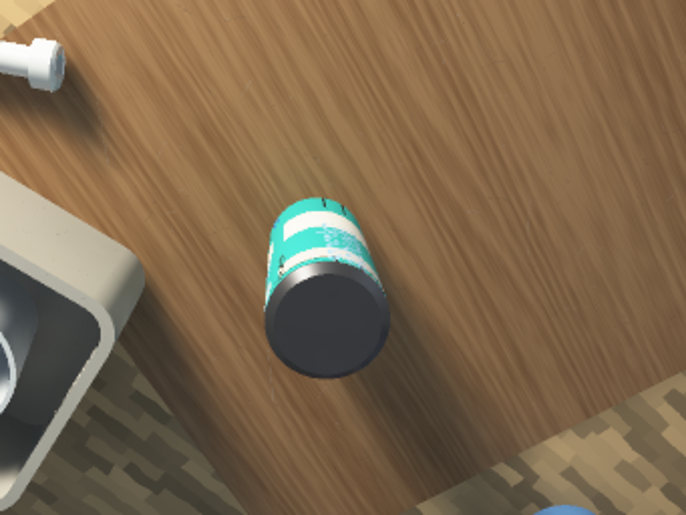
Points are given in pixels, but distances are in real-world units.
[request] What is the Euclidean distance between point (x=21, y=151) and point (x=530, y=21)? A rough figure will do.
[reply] About 0.28 m
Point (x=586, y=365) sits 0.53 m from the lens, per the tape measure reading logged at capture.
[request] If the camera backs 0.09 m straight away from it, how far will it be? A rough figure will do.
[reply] 0.62 m
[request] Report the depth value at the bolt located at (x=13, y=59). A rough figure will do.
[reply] About 0.43 m
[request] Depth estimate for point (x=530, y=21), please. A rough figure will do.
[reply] About 0.47 m
